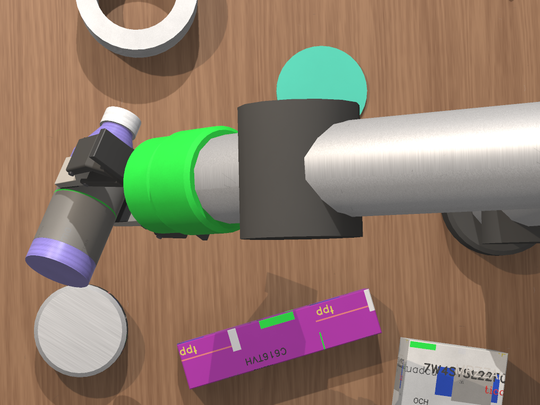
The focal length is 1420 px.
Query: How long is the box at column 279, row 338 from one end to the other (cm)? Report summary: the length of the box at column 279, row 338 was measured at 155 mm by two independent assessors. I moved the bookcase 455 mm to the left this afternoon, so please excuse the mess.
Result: 15.5 centimeters
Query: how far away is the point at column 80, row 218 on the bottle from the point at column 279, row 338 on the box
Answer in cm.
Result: 26.2 centimeters
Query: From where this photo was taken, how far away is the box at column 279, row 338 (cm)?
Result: 109.8 centimeters
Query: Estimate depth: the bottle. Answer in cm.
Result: 89.6 centimeters
